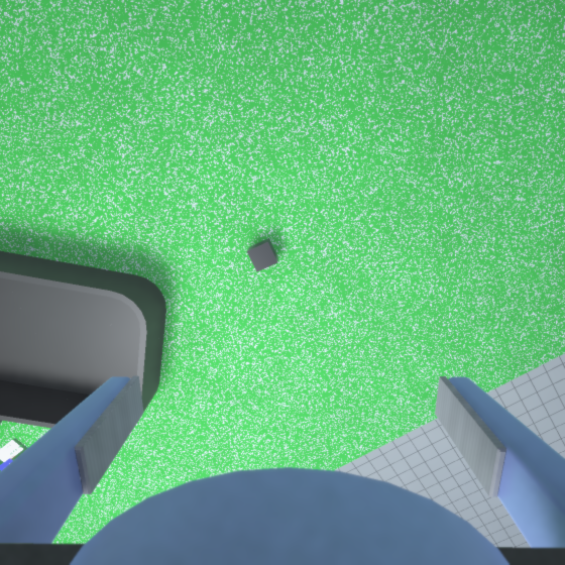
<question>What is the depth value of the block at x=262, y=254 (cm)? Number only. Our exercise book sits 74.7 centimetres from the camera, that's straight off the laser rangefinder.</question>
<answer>38.5</answer>
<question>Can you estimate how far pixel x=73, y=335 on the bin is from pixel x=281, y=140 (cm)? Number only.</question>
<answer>35</answer>
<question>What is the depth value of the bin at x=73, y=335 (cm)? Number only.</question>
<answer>44</answer>
